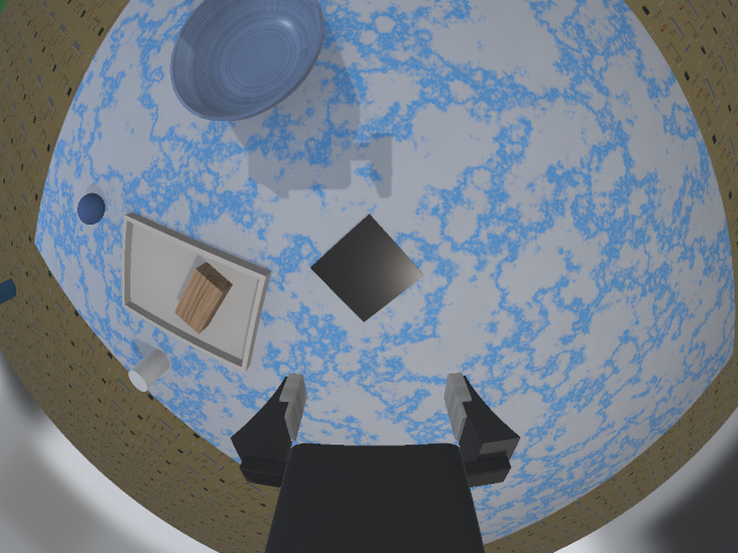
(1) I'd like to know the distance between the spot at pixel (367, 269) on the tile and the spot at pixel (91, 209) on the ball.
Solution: 33.6 centimetres
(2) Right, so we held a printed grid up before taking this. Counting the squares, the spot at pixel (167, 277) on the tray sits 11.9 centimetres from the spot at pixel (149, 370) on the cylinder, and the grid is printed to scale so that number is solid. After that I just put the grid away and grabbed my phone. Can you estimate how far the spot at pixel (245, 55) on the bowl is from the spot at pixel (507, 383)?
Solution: 40.6 centimetres
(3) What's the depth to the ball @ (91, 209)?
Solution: 21.7 centimetres
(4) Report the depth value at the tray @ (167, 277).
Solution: 26.4 centimetres
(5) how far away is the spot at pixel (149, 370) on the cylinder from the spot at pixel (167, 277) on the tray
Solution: 11.9 centimetres
